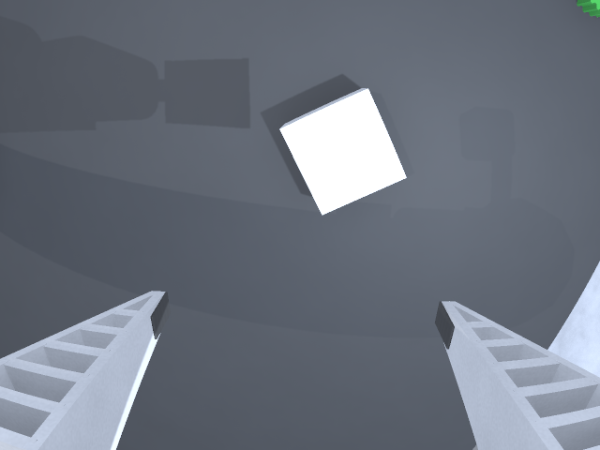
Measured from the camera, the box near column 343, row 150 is 10 inches away.
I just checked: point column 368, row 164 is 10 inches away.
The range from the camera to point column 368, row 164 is 10 inches.
